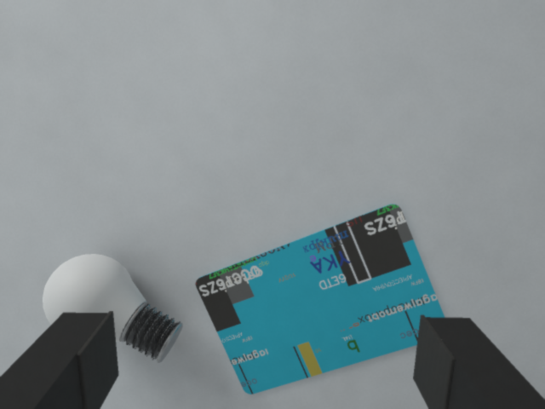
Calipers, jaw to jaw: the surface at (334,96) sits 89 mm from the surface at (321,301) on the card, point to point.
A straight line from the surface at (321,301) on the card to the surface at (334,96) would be 89 mm long.
